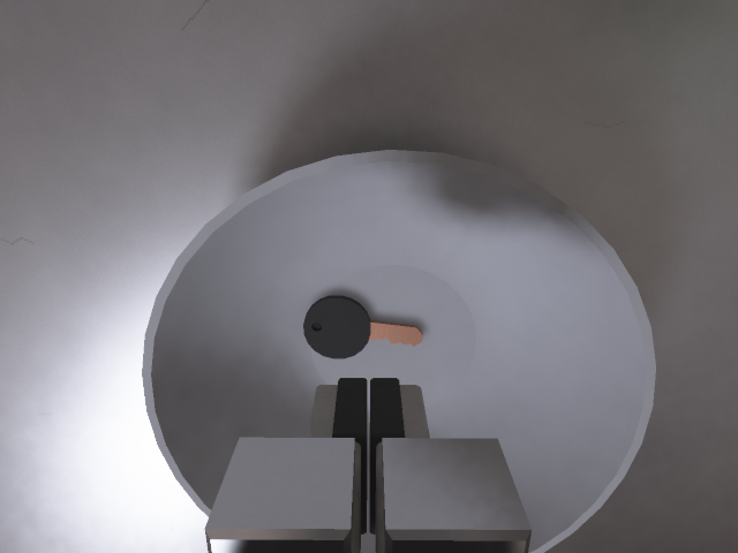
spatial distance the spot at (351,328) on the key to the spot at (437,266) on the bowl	4.2 cm
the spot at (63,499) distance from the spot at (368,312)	18.1 cm
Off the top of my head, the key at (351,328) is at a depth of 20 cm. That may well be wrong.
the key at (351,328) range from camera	19.5 cm
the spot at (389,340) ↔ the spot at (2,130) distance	16.3 cm
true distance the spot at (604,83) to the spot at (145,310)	19.3 cm
